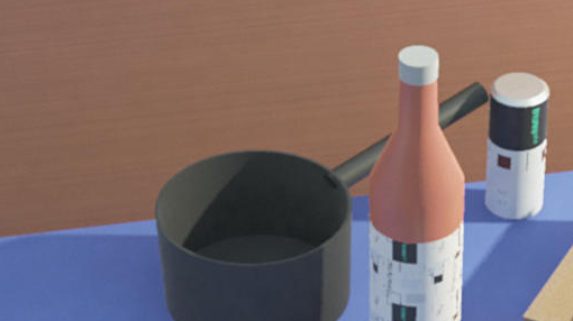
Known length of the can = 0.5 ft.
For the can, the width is 0.2 ft.
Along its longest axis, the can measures 0.5 ft.
